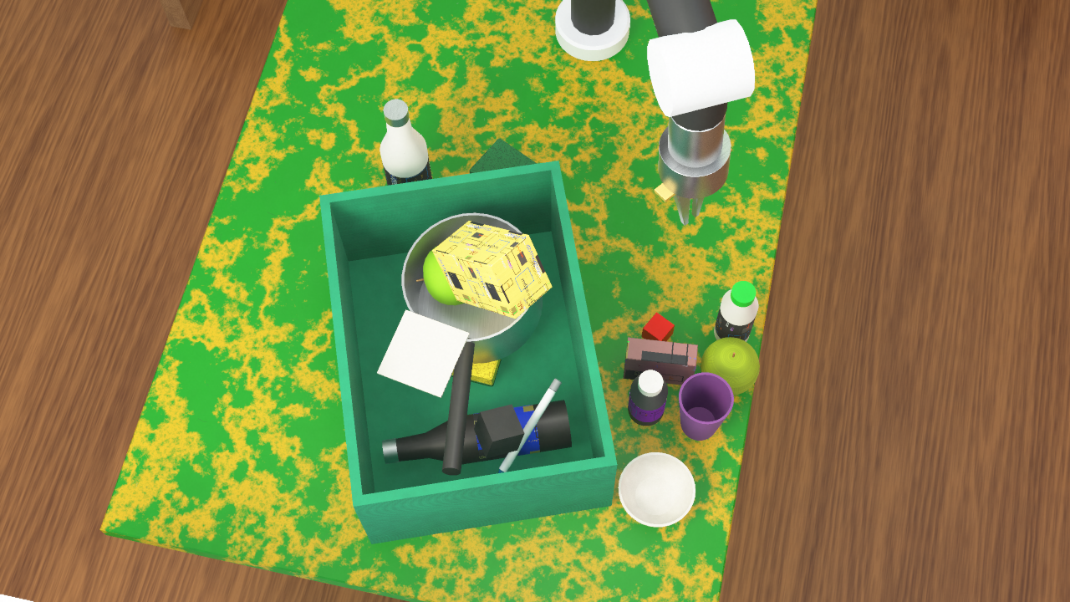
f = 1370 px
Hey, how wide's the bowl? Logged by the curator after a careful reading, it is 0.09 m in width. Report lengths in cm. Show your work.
Physical size ≈ 9.0 cm (from the question)
No estimate is needed, so the answer is 9.0 cm.
